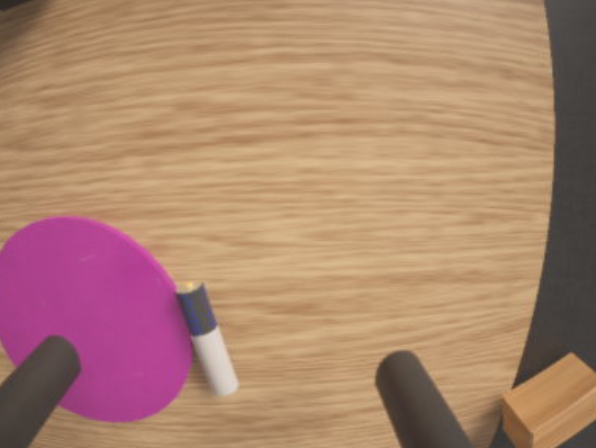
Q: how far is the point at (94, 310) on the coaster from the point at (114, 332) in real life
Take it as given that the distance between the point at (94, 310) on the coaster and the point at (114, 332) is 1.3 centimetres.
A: 1.3 centimetres
